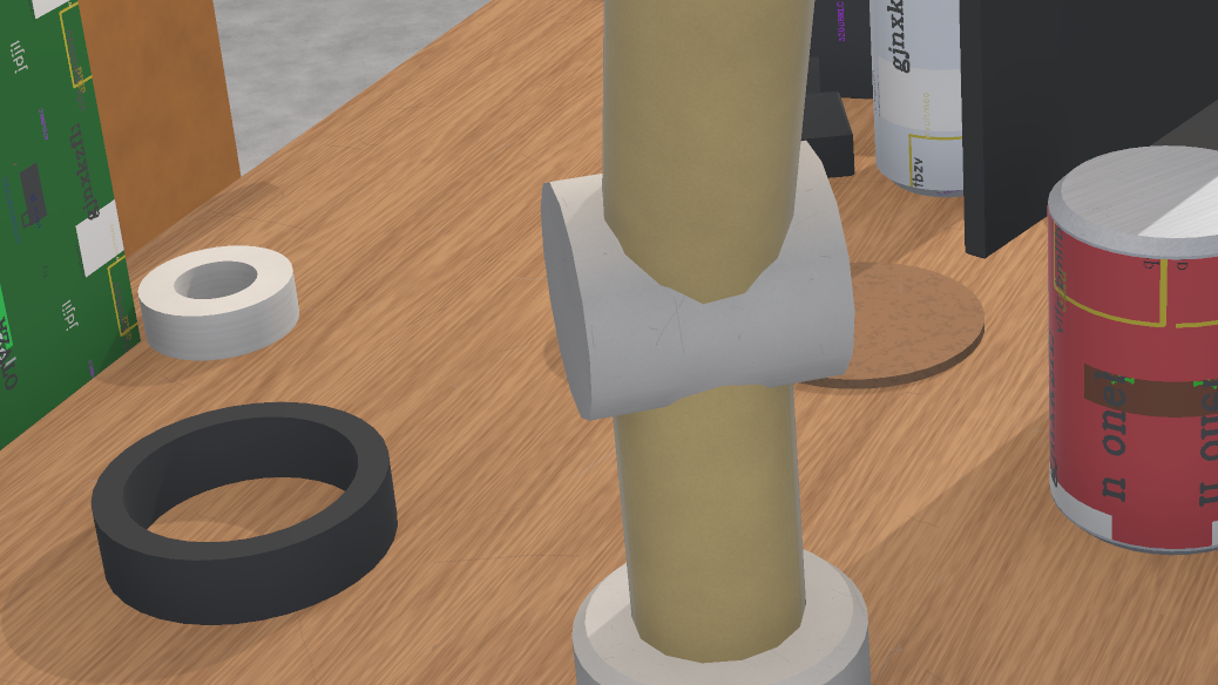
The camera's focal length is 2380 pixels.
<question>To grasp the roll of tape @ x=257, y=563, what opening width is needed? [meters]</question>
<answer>around 0.093 metres</answer>
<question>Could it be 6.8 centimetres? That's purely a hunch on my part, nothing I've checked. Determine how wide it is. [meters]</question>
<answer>around 0.093 metres</answer>
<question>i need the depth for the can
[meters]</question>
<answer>around 0.707 metres</answer>
